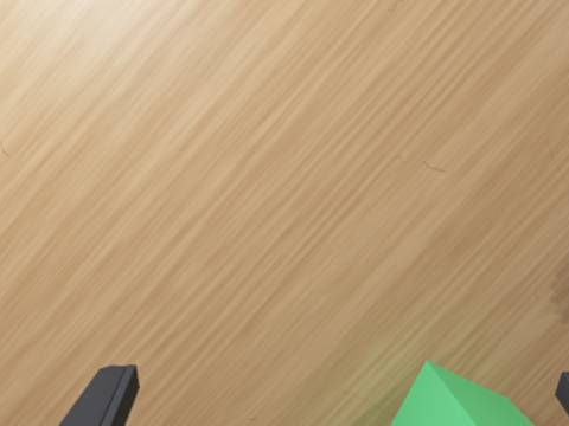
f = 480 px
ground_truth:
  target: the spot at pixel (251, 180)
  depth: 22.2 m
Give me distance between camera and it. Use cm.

I think there's been a mix-up: it looks like 22.2cm, not 22.2 m.

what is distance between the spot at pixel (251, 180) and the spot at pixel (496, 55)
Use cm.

12.5cm

